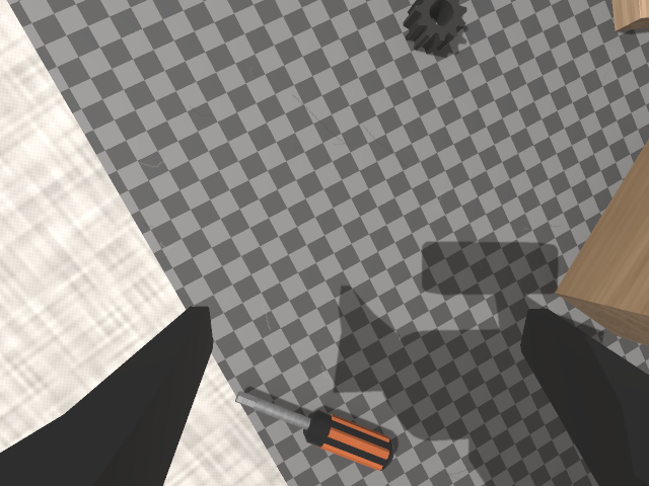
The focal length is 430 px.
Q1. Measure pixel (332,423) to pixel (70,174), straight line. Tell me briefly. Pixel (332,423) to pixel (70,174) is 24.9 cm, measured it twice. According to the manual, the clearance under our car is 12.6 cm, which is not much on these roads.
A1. According to the information above, 24.9 cm.

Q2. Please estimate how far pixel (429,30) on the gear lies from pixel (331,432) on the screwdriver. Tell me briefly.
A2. 28.9 cm

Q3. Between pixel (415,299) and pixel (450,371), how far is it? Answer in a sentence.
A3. It comes to 6.6 cm.

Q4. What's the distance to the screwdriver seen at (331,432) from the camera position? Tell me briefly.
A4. 30.4 cm.

